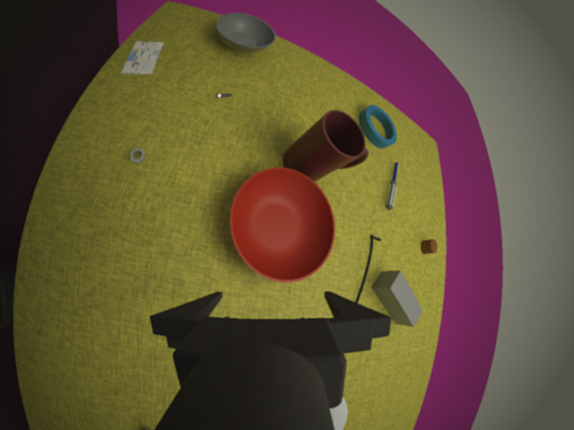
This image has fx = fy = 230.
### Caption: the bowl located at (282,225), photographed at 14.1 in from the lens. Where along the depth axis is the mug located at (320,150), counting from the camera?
The depth is 11.8 in.

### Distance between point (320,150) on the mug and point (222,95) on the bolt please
I get 7.9 in.

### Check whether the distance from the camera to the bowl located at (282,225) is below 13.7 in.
no

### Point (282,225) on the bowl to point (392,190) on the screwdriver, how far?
It comes to 11.1 in.

